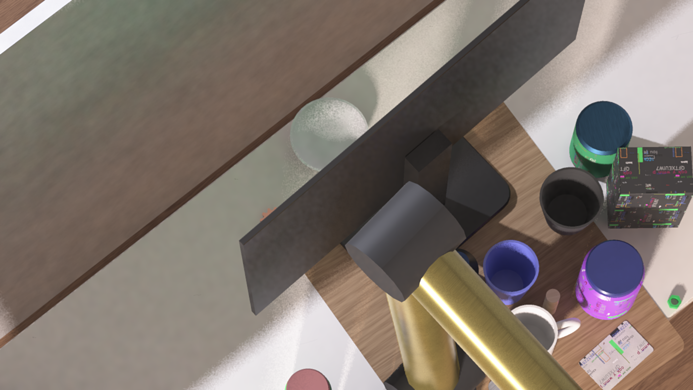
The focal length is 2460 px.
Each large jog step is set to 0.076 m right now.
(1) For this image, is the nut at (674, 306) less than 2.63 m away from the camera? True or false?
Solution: False
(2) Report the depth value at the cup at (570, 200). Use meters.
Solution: 3.26 m
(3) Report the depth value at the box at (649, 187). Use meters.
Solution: 3.1 m
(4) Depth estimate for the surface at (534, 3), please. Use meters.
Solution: 2.86 m
